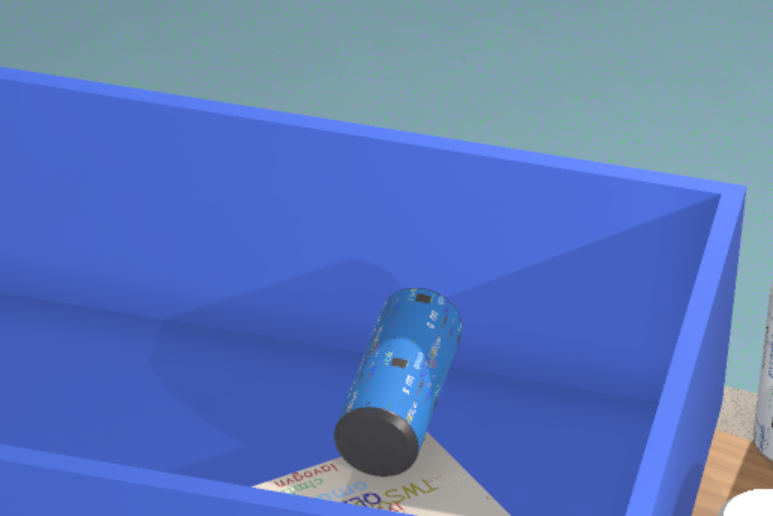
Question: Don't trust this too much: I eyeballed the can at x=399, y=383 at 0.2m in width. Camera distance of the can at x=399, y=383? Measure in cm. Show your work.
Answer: True span ≈ 5.2 cm
Endpoints: (360, 366), (438, 397)
Apparent span = √((438 - 360)² + (397 - 366)²) = 84 px
Focal length ≈ 3600 px
Distance from the camera = focal length × true span / apparent span = 3600 × 5.2 / 84 = 222.9 cm
